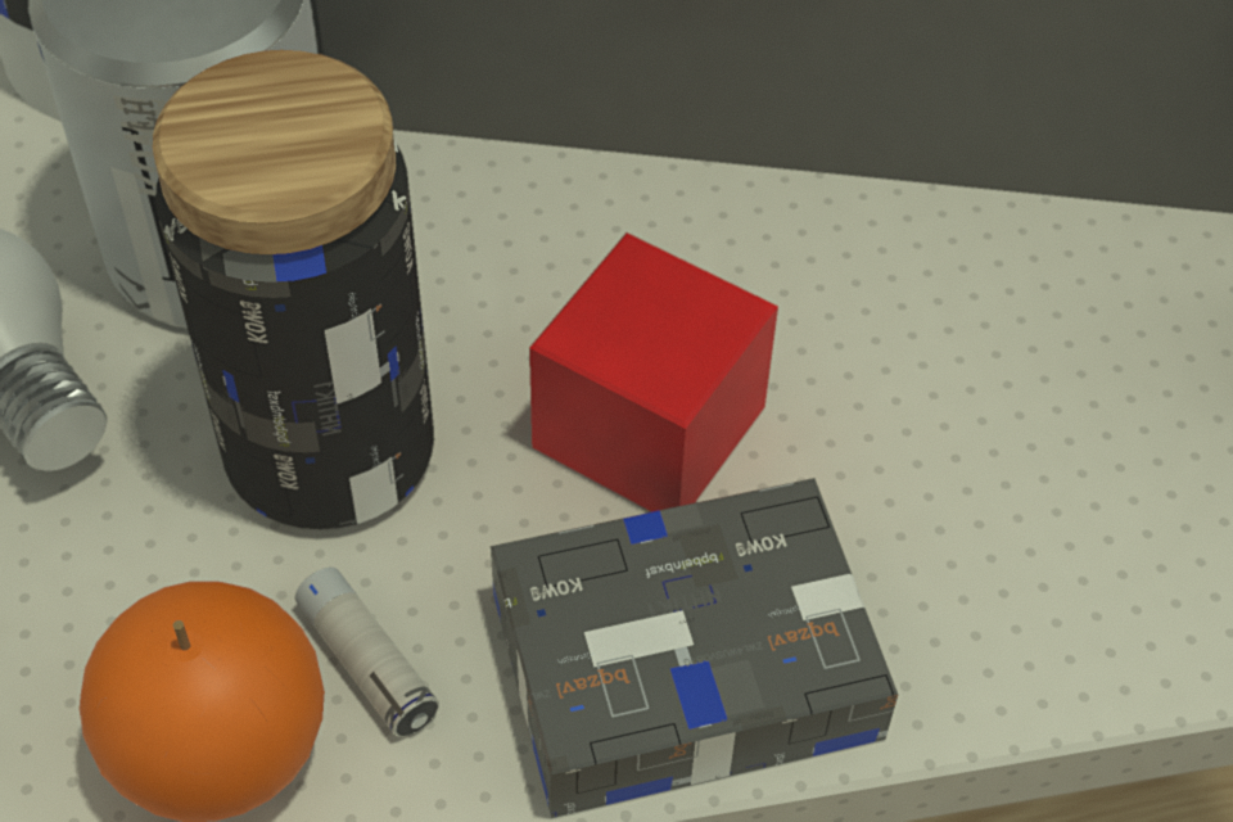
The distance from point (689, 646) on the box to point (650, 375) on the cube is 2.9 inches.
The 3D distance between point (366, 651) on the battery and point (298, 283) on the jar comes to 4.3 inches.
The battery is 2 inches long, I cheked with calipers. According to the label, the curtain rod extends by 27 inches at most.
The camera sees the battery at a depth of 19.2 inches.
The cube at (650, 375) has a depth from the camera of 19.6 inches.
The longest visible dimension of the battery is 2 inches.
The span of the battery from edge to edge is 0.5 inches.
